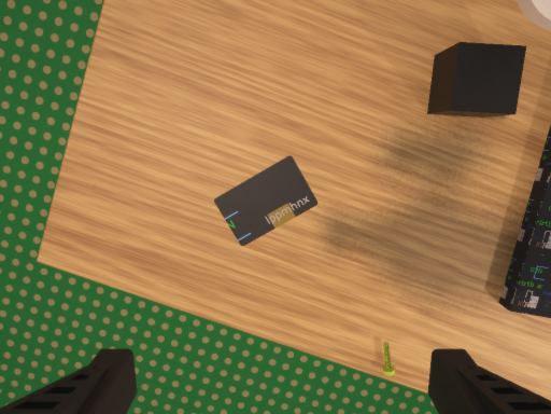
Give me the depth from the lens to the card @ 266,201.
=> Approximately 38.1 cm
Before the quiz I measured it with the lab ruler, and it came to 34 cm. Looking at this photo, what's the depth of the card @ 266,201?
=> 34 cm
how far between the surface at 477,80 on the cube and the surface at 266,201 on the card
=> Approximately 18.1 cm
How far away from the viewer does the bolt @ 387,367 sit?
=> Approximately 35.9 cm
